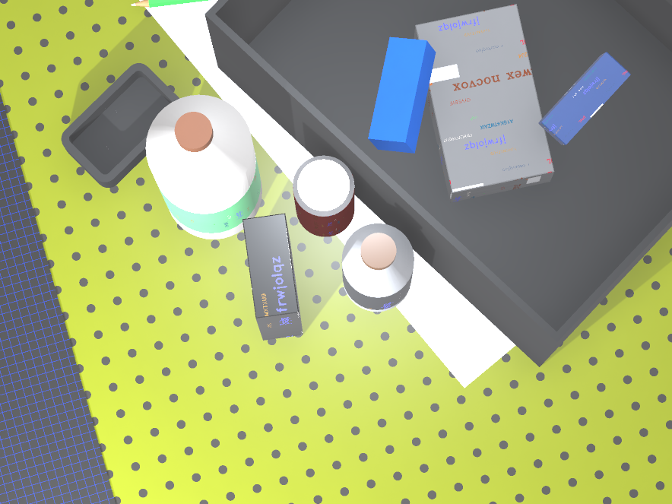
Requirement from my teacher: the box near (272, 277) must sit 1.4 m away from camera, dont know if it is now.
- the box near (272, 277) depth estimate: 2.3 m
